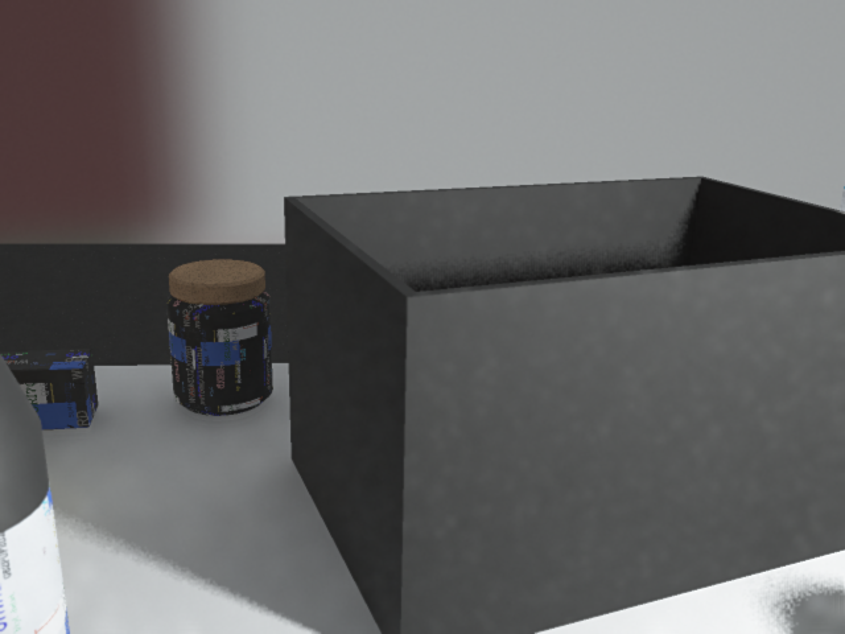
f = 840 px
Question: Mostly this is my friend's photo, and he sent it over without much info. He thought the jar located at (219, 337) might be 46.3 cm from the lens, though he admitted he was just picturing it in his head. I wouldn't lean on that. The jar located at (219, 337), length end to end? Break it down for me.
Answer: Depth ≈ 59.6 cm
Opposite edges: (216, 260), (222, 414)
Size in pixels = sqrt((222 - 216)^2 + (414 - 260)^2) = 154 px
Physical size = depth * size in pixels / focal length = 59.6 * 154 / 840 = 10.9 cm
